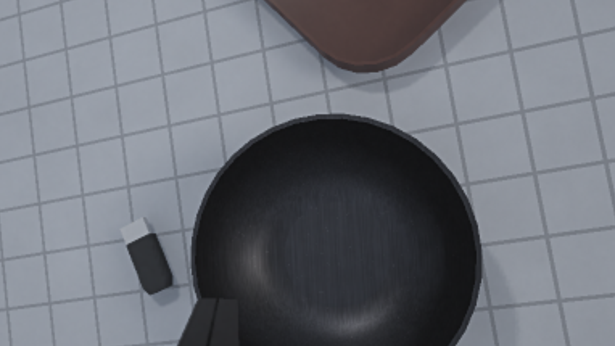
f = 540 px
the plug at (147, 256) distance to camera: 37.3 cm
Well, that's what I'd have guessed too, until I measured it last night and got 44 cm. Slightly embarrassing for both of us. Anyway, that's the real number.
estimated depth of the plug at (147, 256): 44 cm
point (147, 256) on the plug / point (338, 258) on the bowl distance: 16.1 cm
